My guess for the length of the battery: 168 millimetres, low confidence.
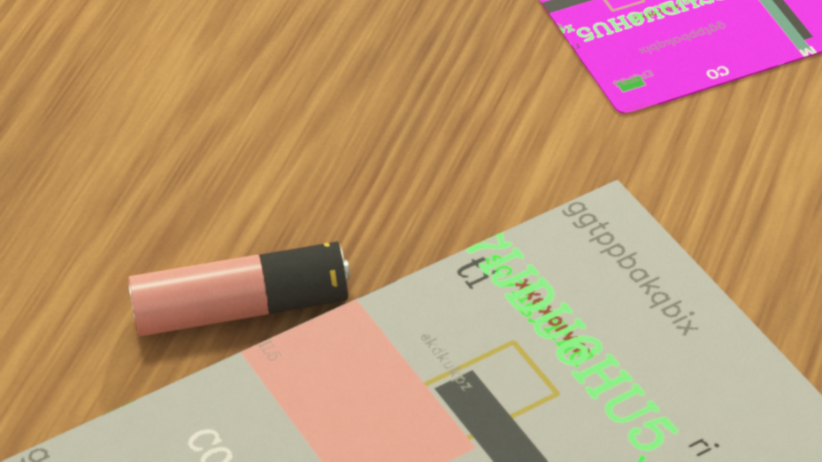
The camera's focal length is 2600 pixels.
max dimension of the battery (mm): 50
